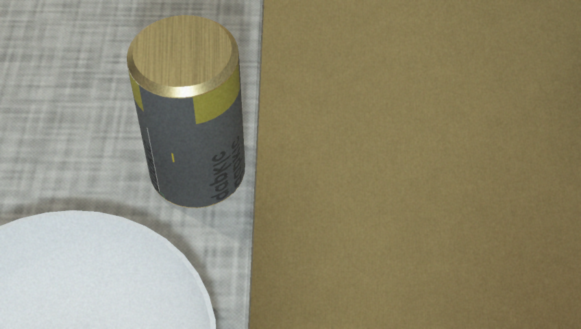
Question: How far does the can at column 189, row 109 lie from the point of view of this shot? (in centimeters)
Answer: 52.1 centimeters

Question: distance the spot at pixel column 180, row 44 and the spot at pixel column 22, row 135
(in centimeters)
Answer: 17.8 centimeters

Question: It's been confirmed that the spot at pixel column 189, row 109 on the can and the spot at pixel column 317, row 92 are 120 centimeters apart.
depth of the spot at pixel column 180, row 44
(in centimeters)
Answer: 52.3 centimeters

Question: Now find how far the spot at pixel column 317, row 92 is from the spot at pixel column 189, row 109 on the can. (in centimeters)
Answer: 120 centimeters

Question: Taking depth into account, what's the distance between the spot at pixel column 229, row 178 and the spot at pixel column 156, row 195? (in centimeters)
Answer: 5.6 centimeters

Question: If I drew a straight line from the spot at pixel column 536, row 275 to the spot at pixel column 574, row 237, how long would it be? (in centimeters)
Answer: 10.7 centimeters

